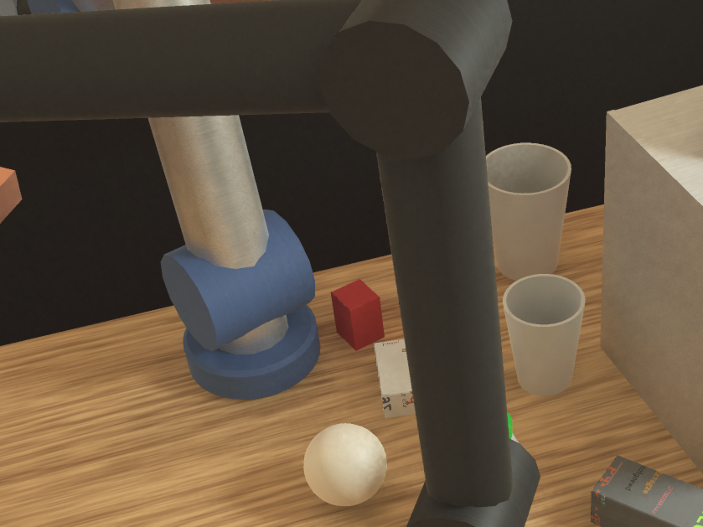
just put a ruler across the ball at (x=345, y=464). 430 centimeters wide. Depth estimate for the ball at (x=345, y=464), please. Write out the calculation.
430 centimeters can't be right, so I'll go by the picture.
Actual span ≈ 6.4 cm
Opposite edges: (315, 494), (373, 436)
Apparent span = √((373 - 315)² + (494 - 436)²) = 82 px
Focal length ≈ 1290 px
Depth = focal length · actual span / apparent span = 1290 · 6.4 / 82 = 100.7 cm
